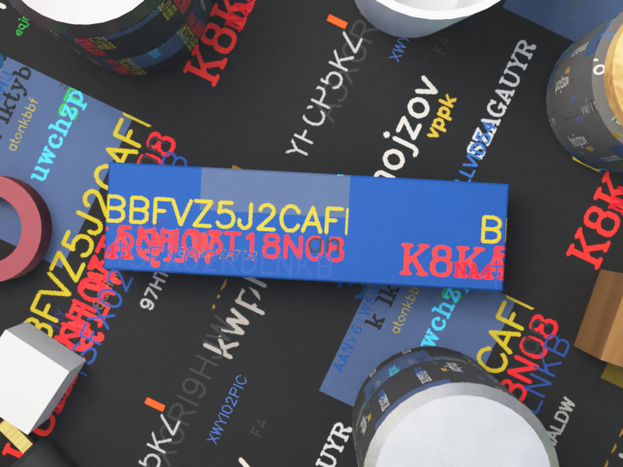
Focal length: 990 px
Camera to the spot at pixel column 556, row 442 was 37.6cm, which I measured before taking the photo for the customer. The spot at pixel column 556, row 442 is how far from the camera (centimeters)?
37.6cm

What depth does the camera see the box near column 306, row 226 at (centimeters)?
34.3cm

